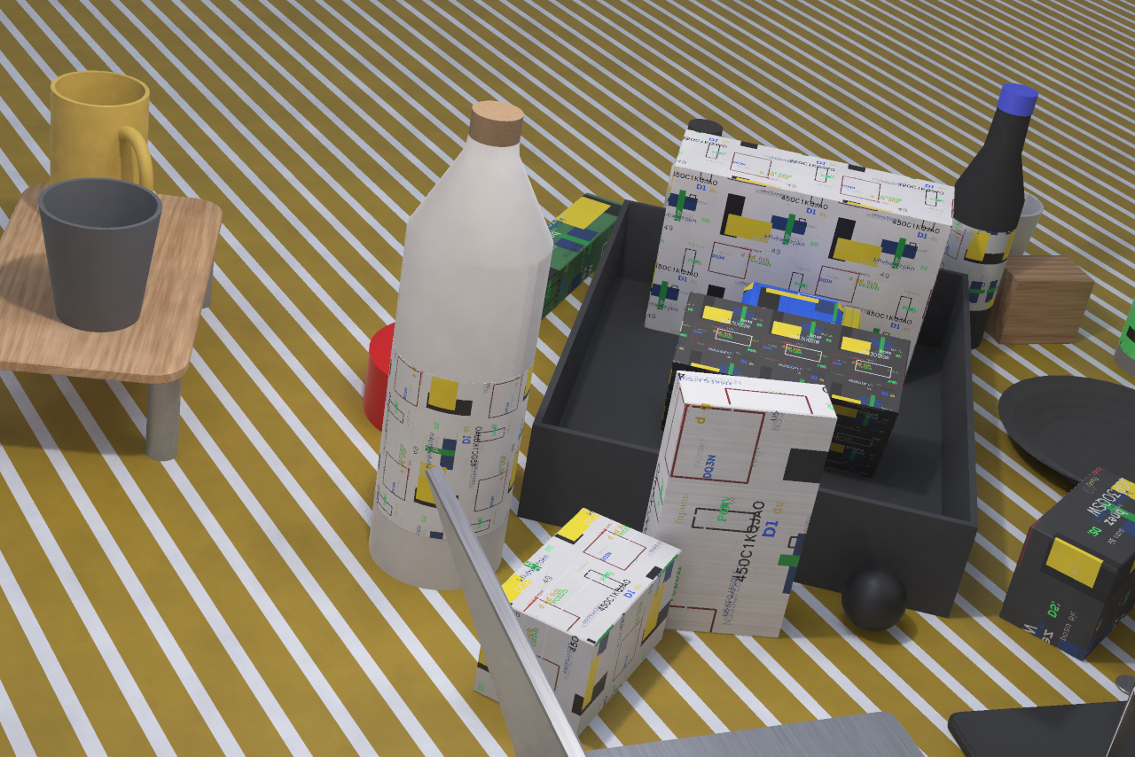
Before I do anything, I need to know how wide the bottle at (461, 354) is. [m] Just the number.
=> 0.09
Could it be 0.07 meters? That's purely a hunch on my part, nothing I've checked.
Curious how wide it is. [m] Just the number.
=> 0.09
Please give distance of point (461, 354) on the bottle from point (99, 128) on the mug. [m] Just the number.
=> 0.38
